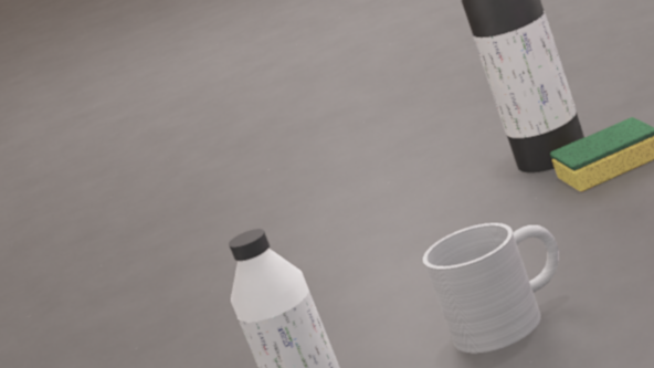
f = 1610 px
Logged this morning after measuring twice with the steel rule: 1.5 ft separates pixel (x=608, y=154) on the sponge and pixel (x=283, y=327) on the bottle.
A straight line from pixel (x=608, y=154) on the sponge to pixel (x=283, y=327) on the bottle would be 1.5 ft long.
